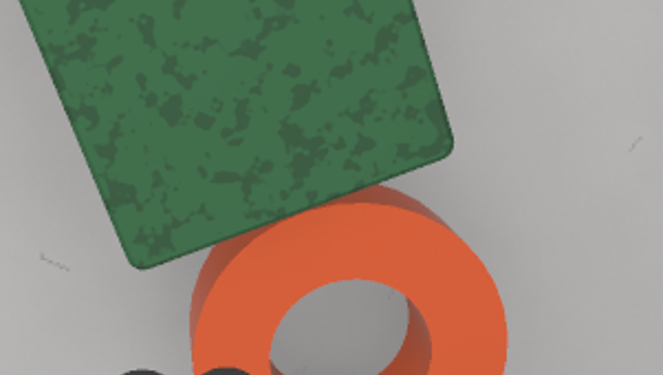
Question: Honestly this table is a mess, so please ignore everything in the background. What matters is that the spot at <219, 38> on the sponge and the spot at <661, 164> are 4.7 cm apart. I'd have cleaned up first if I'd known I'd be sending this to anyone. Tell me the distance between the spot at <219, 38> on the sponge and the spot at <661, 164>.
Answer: 4.7 cm

